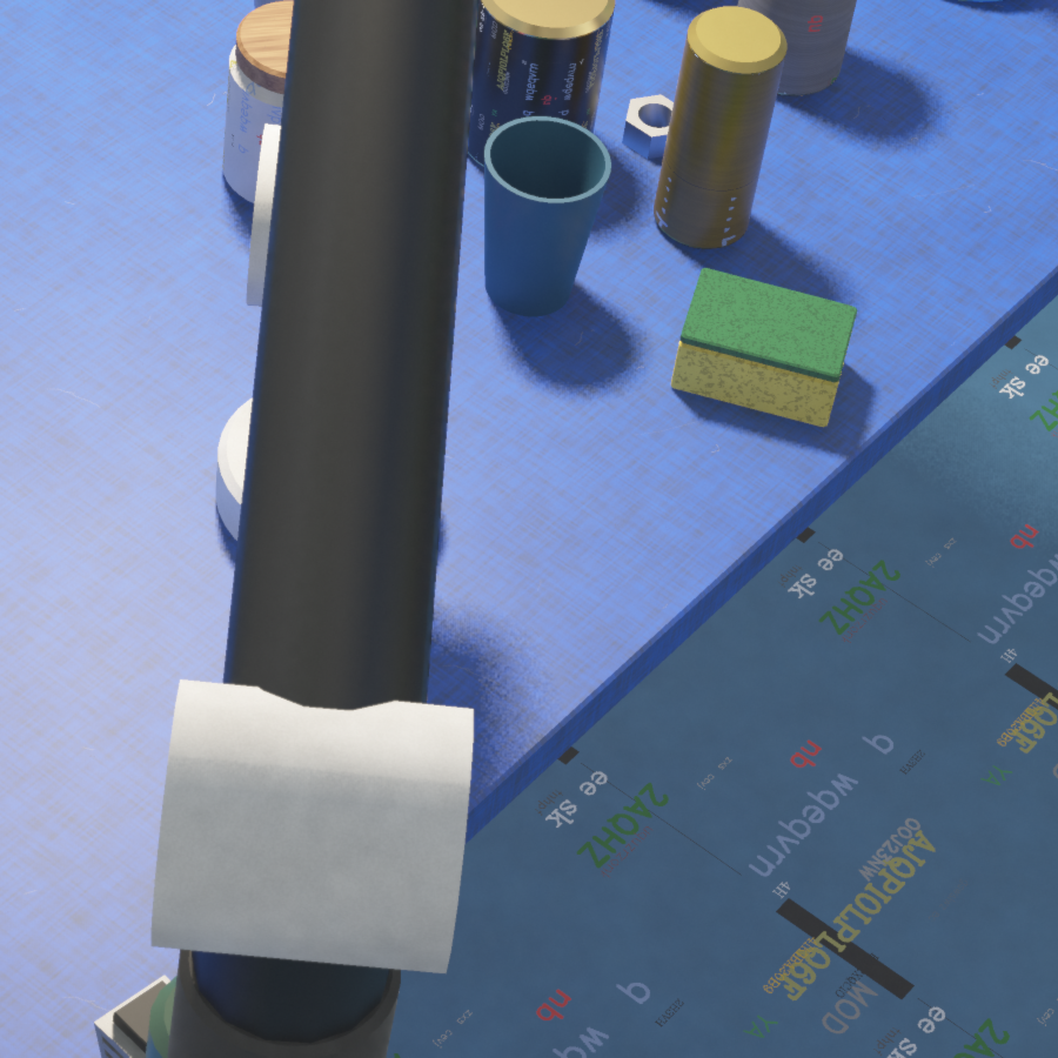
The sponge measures 9 cm across.
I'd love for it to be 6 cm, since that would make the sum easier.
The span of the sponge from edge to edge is 9 cm.
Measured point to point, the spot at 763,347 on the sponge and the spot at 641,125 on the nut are 20 cm apart.
